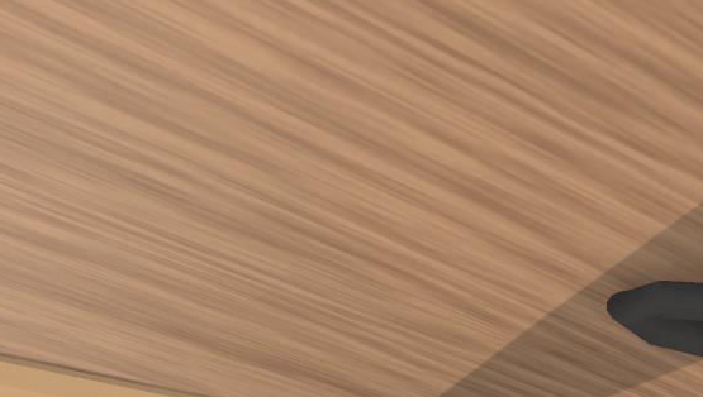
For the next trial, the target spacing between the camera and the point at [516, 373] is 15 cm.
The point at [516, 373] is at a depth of 11 cm.
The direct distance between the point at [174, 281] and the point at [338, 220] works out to 2 cm.
